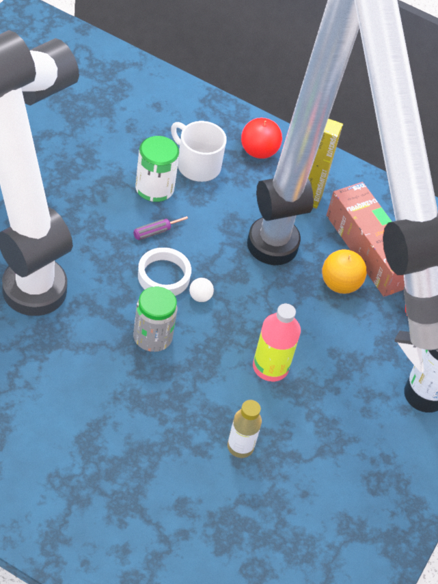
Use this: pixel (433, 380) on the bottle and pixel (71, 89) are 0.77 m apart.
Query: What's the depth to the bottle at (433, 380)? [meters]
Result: approximately 1.66 m
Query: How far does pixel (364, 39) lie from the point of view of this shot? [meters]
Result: approximately 1.37 m
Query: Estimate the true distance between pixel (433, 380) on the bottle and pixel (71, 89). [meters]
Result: 0.77 m
